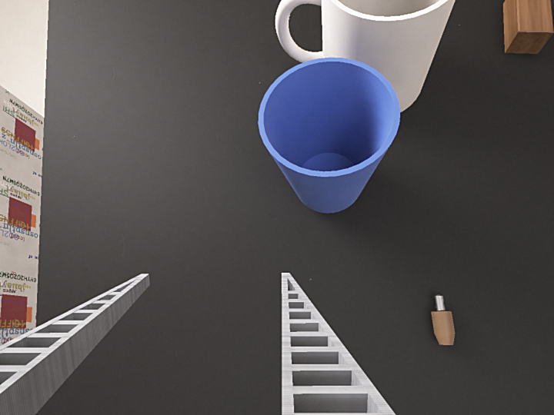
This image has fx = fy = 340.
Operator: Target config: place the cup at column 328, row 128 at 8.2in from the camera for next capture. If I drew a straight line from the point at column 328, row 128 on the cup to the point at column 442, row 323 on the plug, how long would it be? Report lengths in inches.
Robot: About 6.1in
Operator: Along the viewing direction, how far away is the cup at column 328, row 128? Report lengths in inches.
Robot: About 10in
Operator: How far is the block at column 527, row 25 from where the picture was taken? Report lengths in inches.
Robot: About 10.6in
